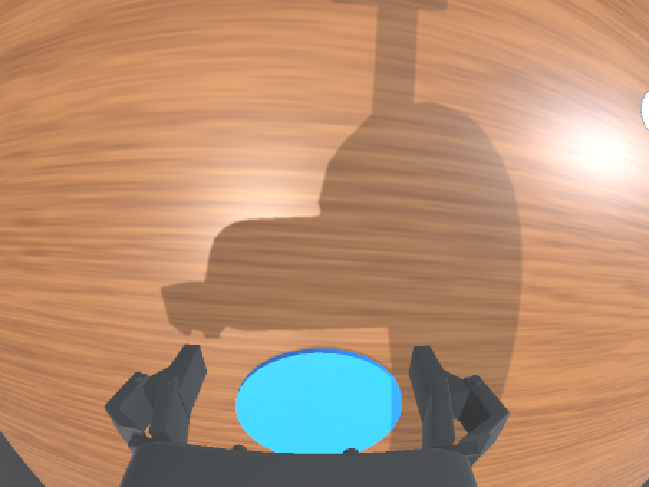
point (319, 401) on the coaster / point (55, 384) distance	7.9 inches
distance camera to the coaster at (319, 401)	7.1 inches
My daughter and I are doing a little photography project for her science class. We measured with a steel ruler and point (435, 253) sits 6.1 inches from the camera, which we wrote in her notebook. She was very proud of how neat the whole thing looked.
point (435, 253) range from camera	6.1 inches
